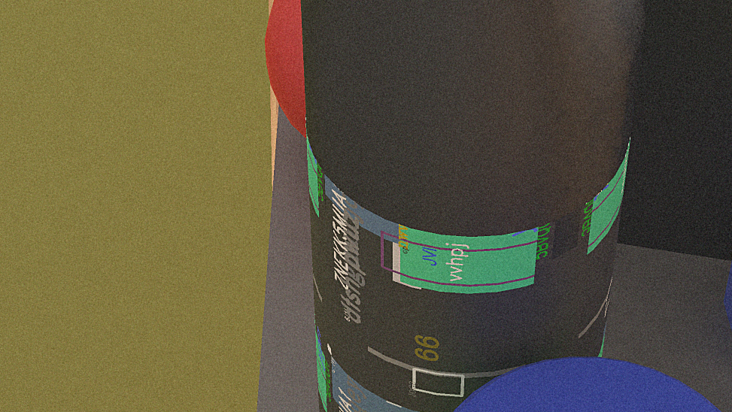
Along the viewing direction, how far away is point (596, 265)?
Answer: 0.447 m
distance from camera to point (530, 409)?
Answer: 0.435 m
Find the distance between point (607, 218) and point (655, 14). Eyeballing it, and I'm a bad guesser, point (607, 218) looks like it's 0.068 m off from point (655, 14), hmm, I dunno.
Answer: 0.124 m
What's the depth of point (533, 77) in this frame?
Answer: 0.388 m
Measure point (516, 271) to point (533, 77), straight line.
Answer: 0.057 m
